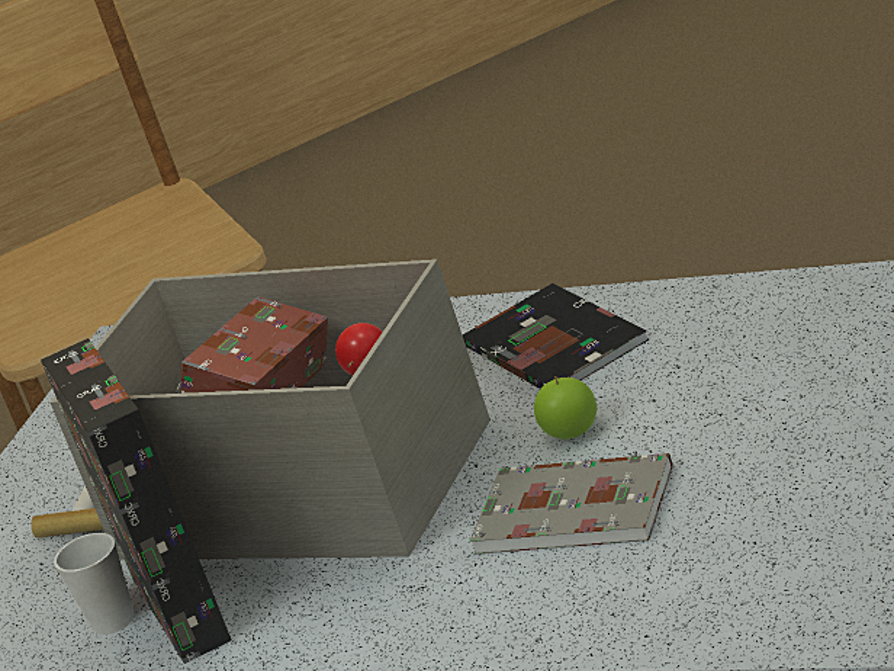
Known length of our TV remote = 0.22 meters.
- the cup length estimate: 0.11 meters
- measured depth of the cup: 2.83 meters
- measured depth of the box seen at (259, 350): 2.92 meters
